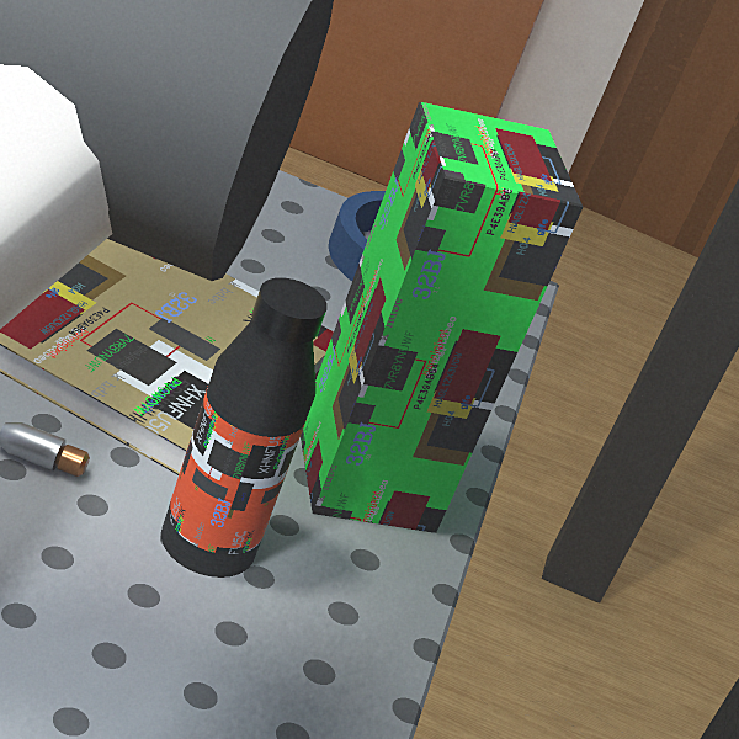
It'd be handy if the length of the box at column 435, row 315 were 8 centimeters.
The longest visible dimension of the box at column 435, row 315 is 21 centimeters.
